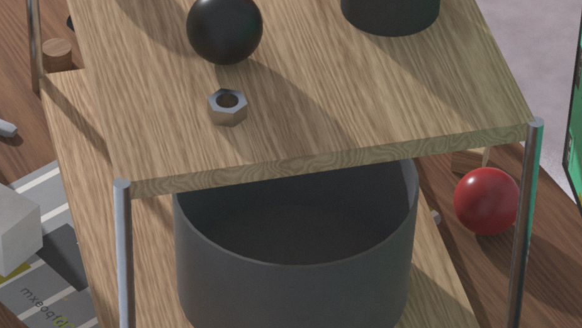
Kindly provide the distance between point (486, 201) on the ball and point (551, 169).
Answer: 1.1 m
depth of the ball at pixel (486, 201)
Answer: 1.93 m
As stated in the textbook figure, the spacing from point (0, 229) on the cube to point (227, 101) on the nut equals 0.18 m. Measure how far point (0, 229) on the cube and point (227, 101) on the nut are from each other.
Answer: 0.18 m
